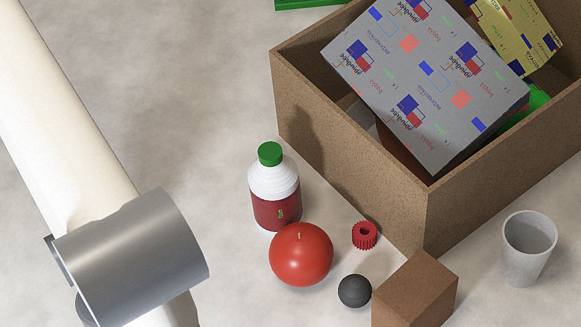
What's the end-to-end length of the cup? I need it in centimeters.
10 cm
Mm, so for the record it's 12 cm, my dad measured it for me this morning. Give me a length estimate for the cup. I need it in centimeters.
12 cm
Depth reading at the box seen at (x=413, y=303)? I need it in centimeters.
123.5 cm
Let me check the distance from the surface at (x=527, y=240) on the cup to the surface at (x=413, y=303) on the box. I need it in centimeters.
23.6 cm
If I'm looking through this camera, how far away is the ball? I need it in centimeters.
131.9 cm
